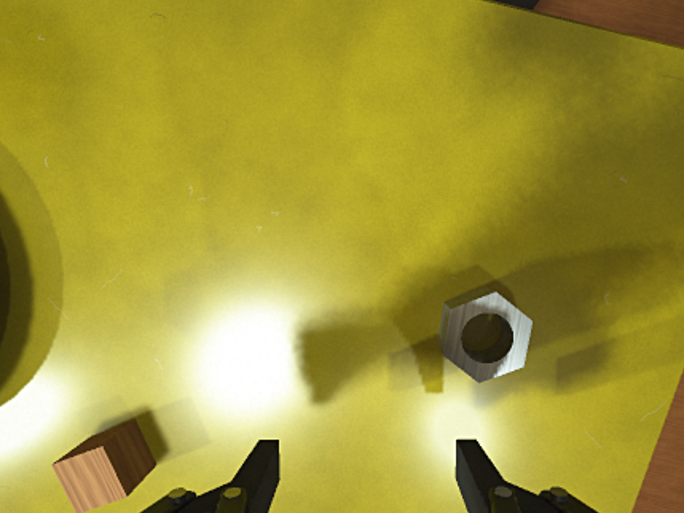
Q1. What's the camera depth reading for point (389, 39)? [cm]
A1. 17.2

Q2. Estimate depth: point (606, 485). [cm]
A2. 17.6

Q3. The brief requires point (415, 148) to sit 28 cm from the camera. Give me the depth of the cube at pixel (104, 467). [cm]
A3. 17.1

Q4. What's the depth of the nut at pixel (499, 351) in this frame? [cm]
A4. 16.6

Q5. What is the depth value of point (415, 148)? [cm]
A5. 17.4

